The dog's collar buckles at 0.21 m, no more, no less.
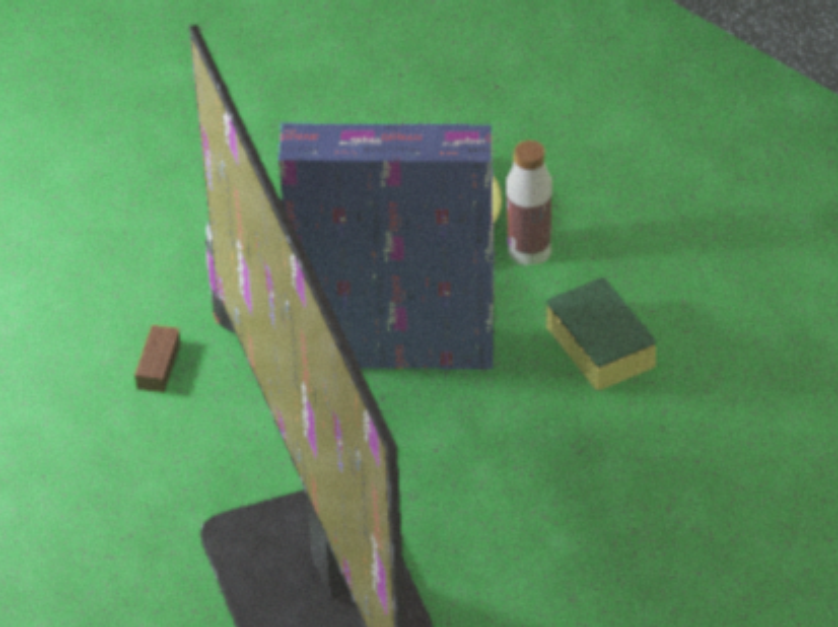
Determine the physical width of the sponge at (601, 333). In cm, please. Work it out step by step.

Distance from the camera ≈ 318.4 cm
Endpoints: (572, 356), (629, 310)
Apparent span = √((629 - 572)² + (356 - 310)²) = 73 px
Focal length ≈ 3250 px
Actual span = distance from the camera · apparent span / focal length = 318.4 · 73 / 3250 = 7.2 cm
